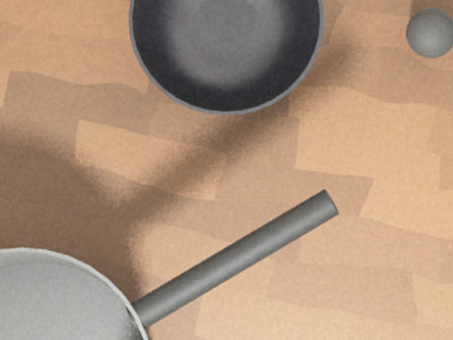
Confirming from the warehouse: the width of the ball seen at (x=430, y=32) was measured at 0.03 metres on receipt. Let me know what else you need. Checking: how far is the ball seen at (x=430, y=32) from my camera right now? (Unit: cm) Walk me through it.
Real span = 3.0 cm (as stated)
Edges: (414, 16), (448, 50)
Span in pixels = √((448 − 414)² + (50 − 16)²) = 48 px
Focal length ≈ 1560 px
Distance = focal length × real span / span in pixels = 1560 × 3.0 / 48 = 97.5 cm
